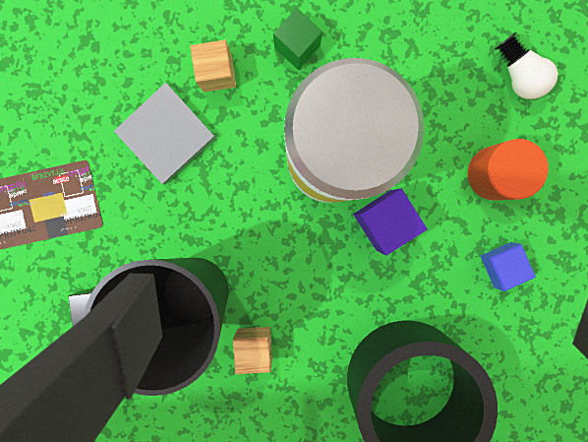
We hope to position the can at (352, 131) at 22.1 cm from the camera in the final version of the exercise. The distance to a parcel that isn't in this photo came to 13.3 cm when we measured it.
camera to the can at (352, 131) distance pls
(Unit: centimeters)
approximately 17.7 centimetres

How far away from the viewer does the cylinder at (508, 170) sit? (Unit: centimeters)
approximately 26.6 centimetres

